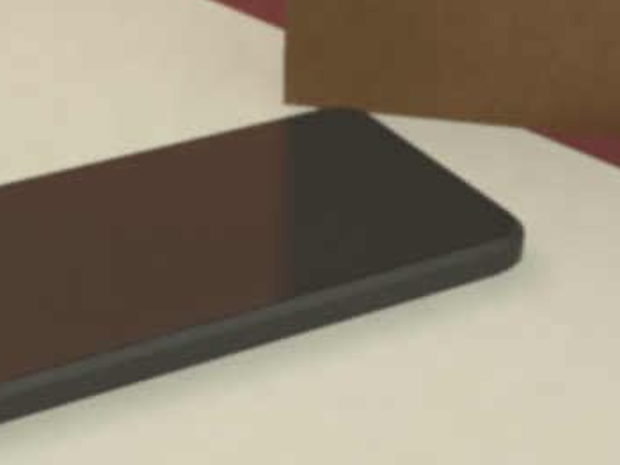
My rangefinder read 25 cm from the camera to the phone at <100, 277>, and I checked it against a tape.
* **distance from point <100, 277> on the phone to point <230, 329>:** 2 cm
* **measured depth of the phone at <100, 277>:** 25 cm
